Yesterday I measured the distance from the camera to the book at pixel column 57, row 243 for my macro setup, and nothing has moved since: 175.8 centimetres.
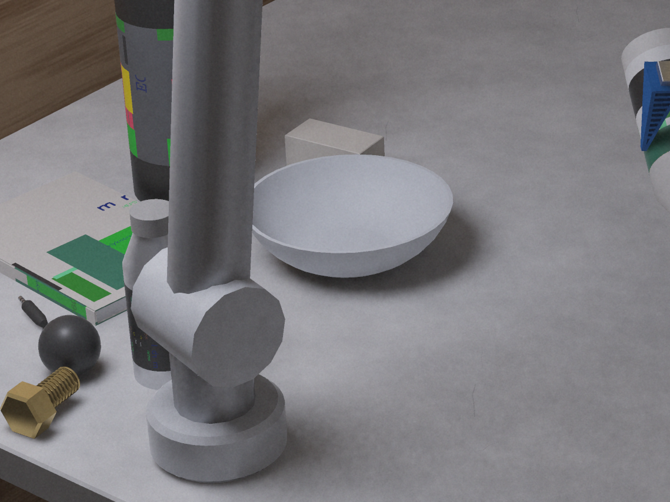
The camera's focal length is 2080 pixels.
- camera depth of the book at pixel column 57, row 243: 175.8 centimetres
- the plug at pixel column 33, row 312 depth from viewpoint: 166.7 centimetres
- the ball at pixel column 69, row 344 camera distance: 156.7 centimetres
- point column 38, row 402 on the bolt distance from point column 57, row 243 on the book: 27.1 centimetres
